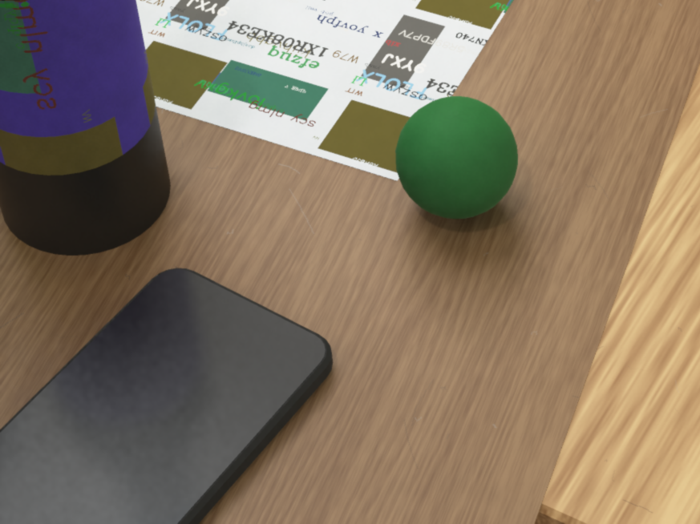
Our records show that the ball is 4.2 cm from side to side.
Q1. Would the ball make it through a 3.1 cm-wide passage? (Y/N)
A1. N

